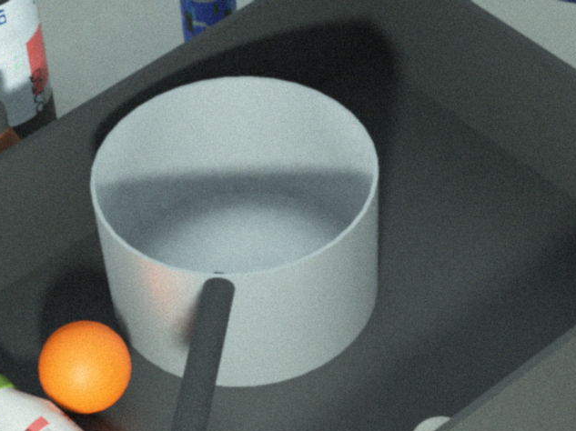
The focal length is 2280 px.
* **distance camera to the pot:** 1.7 meters.
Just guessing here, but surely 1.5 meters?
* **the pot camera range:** 1.7 meters.
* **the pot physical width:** 0.2 meters.
